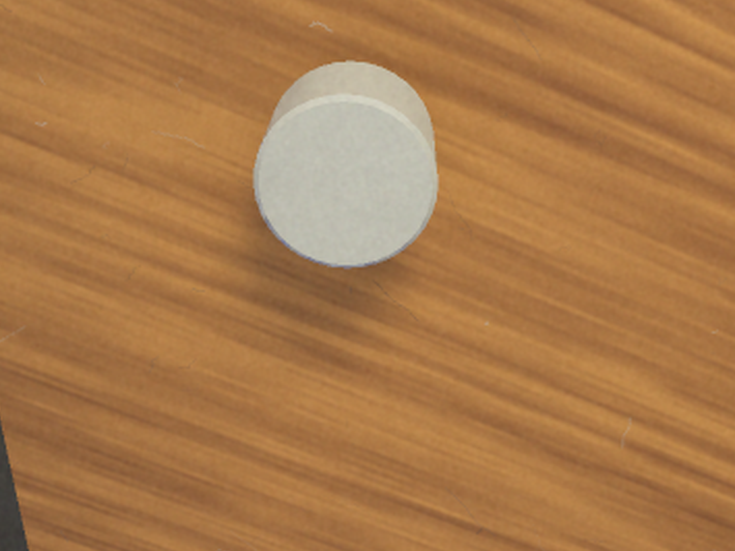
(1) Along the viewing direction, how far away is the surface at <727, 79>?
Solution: ~22.8 centimeters.
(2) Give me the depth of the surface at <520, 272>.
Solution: ~25 centimeters.
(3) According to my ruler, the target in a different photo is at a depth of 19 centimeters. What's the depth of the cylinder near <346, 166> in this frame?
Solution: ~20.8 centimeters.
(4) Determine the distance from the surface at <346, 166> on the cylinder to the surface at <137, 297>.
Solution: ~7.8 centimeters.
